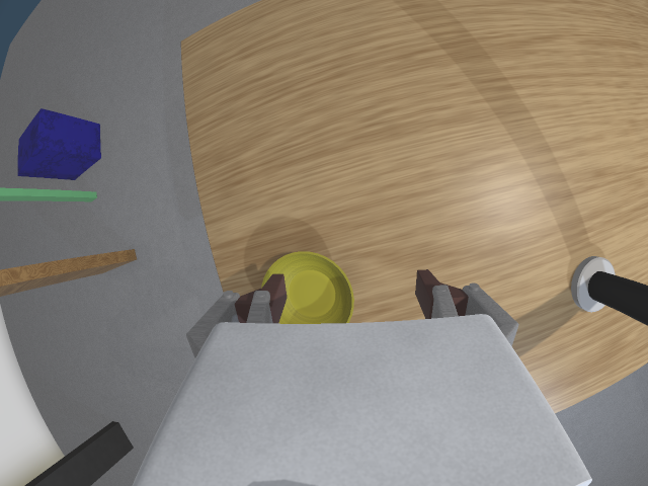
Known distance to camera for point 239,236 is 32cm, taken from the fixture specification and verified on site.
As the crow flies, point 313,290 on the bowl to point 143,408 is 133.5cm.
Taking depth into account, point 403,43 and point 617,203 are 31.5cm apart.
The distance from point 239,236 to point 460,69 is 30.4cm.
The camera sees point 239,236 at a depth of 32cm.
